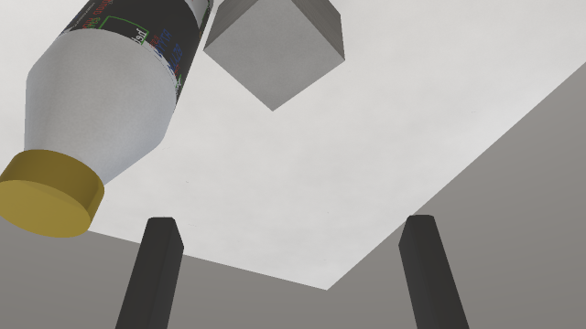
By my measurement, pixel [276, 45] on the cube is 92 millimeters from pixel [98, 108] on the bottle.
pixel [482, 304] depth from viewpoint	1959 millimeters
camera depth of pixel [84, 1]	231 millimeters
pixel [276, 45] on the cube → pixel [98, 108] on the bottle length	92 millimeters
